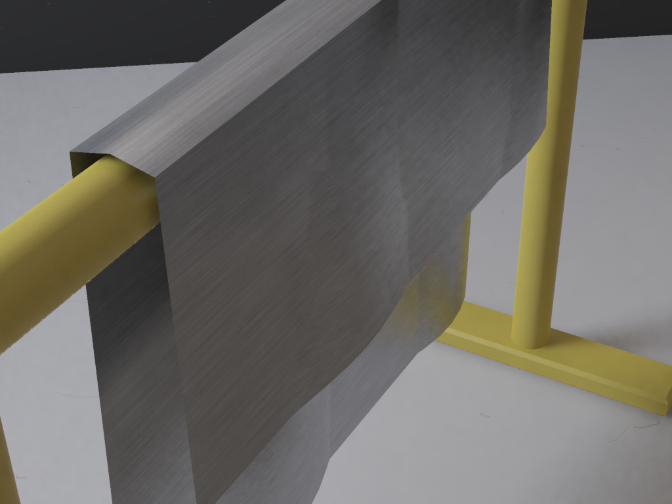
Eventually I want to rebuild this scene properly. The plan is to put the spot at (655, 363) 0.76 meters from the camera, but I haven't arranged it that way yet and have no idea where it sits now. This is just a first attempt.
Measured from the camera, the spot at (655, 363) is 0.63 meters away.
